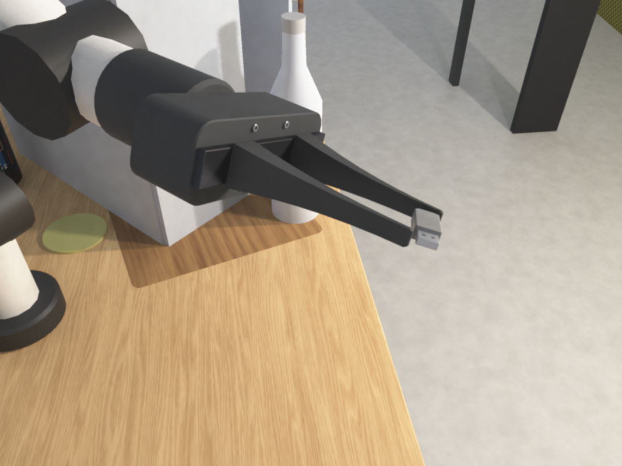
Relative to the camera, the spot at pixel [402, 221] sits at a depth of 225.1 cm.
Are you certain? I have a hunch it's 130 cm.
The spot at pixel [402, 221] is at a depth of 225.1 cm.
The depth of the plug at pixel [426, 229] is 30 cm.
